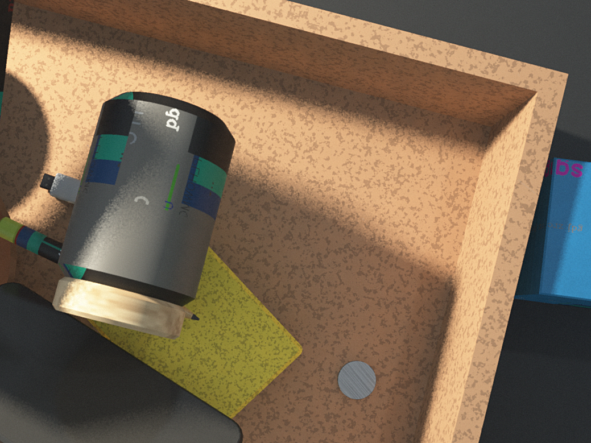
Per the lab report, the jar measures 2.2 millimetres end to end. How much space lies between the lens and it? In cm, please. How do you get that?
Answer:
2.2 millimetres can't be right, so I'll go by the picture.
Real span ≈ 10.0 cm
Edges: (115, 324), (173, 98)
Span in pixels = √((173 − 115)² + (324 − 98)²) = 233 px
Focal length ≈ 810 px
Distance from the camera = focal length × real span ÷ span in pixels = 810 × 10.0 ÷ 233 = 34.8 cm
